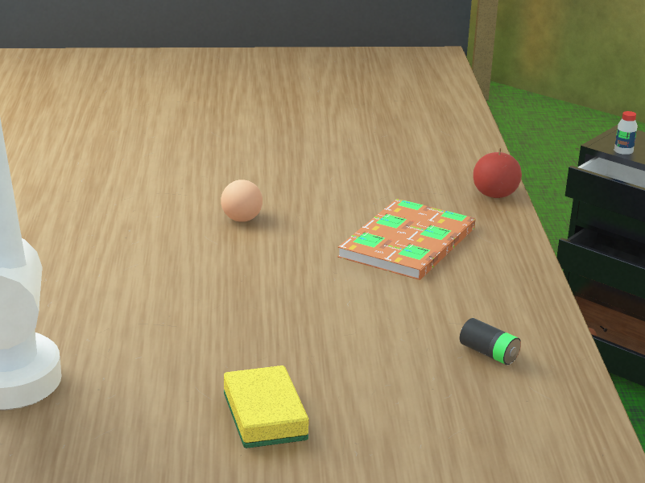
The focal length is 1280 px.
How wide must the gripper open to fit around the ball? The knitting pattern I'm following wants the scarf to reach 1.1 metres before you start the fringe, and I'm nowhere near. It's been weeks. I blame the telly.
0.06 metres

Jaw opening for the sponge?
0.07 metres

